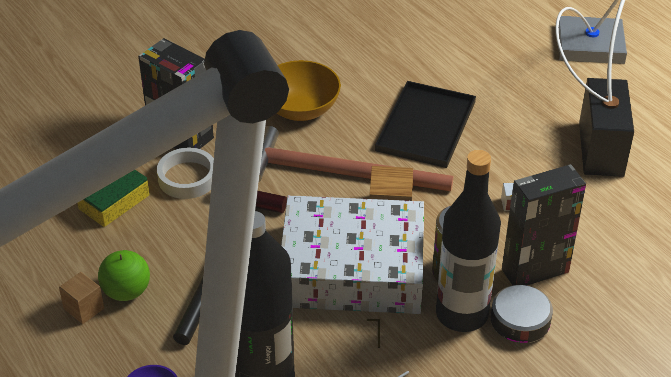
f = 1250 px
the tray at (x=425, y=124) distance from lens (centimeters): 209.1
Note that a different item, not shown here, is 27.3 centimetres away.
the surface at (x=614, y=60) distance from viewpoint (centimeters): 220.7
